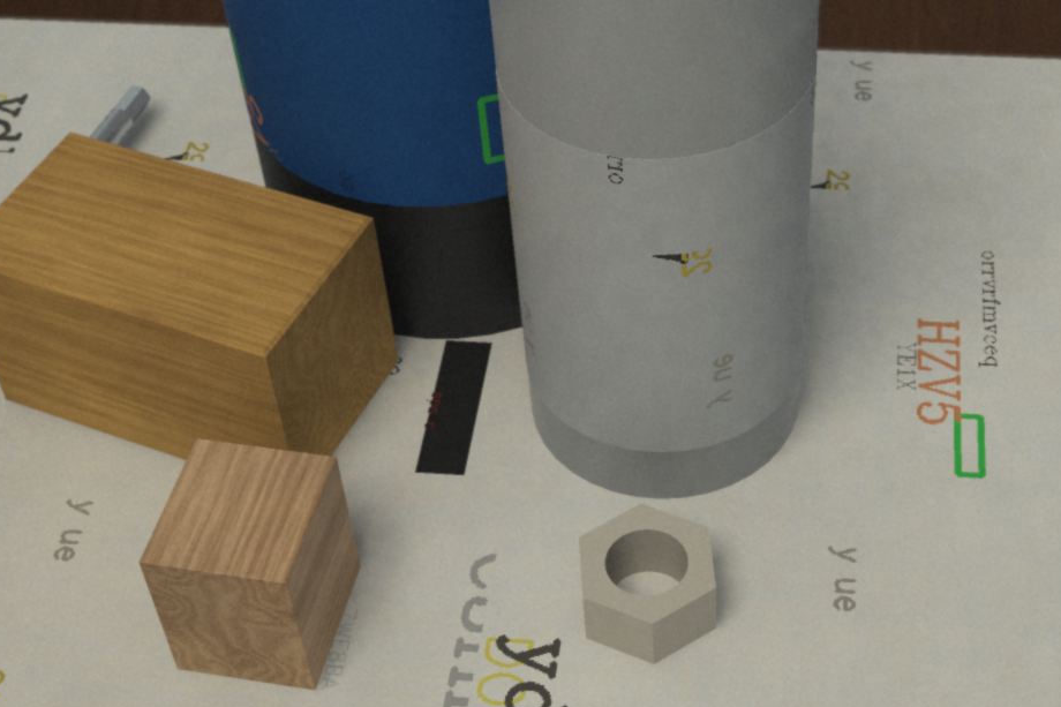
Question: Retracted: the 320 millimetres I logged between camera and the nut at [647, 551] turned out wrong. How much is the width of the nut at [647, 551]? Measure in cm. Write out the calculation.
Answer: Distance from the camera ≈ 36.9 cm
Edge pixels: (583, 588), (714, 579)
Apparent size = √((714 - 583)² + (588 - 579)²) = 131 px
Focal length ≈ 1920 px
Real size = distance from the camera · apparent size / focal length = 36.9 · 131 / 1920 = 2.5 cm
